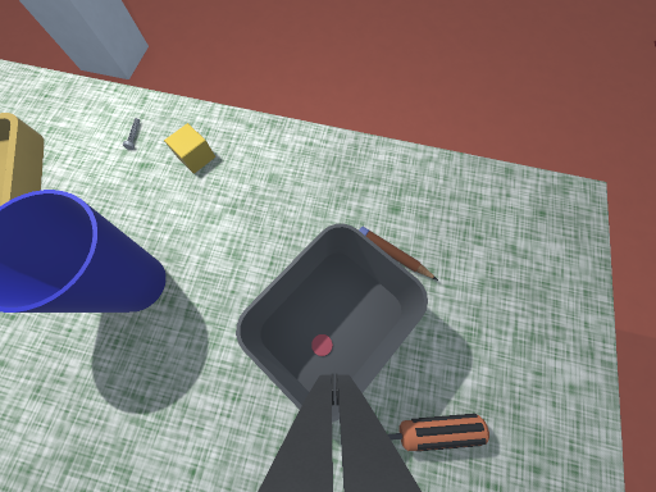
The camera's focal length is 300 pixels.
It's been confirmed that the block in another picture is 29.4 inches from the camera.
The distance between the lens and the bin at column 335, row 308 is 11.5 inches.
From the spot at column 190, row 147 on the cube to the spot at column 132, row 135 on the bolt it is 3.7 inches.
